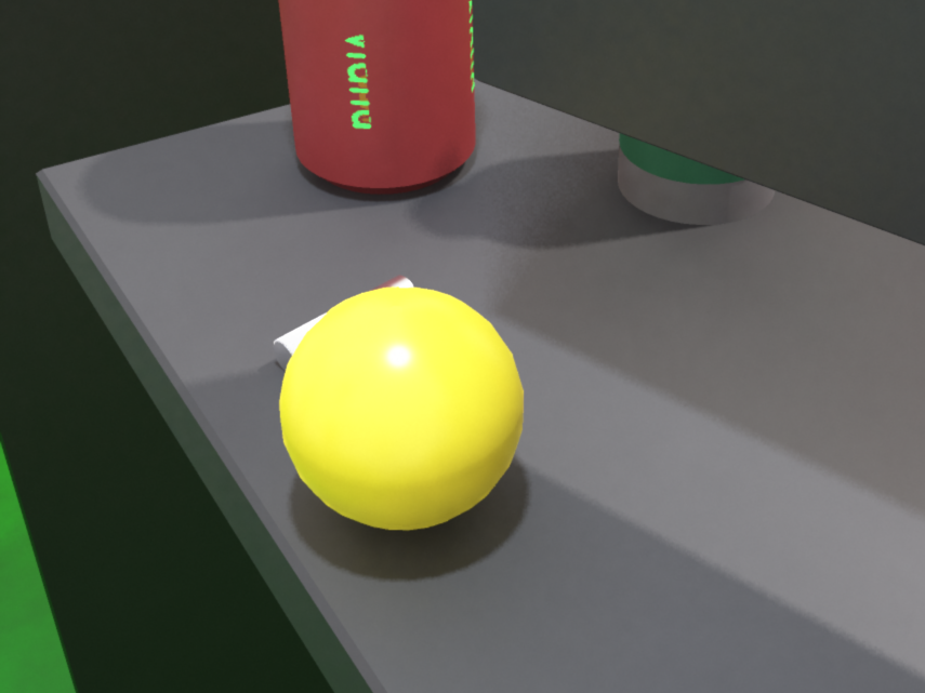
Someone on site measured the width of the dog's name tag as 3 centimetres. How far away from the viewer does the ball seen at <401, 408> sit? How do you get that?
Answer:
Actual size ≈ 5.5 cm
Opposite edges: (280, 408), (523, 408)
Apparent size = 523 − 280 = 243 px
Focal length ≈ 1400 px
Distance from the camera = focal length × actual size / apparent size = 1400 × 5.5 / 243 = 31.7 cm
